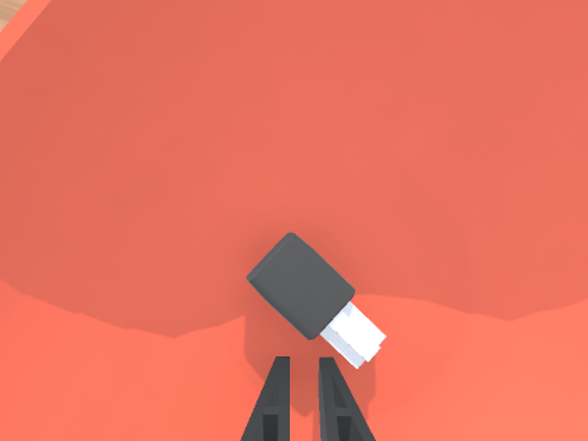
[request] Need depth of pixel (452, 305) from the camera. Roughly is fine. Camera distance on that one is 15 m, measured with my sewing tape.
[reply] It looks closer to 15 cm, so I'd double-check that 15 m.
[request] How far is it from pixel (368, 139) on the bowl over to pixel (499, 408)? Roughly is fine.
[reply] 8 cm.
